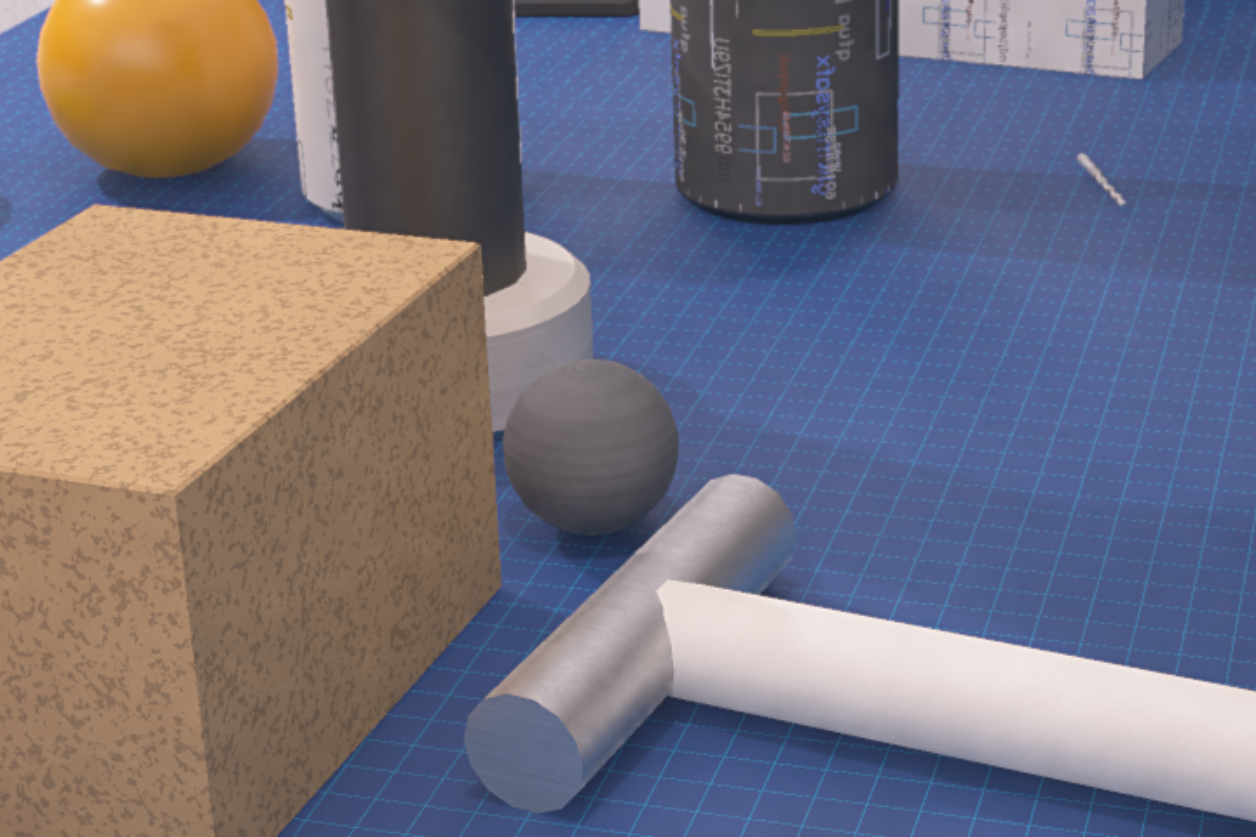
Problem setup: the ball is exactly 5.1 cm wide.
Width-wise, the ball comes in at 5.1 cm.
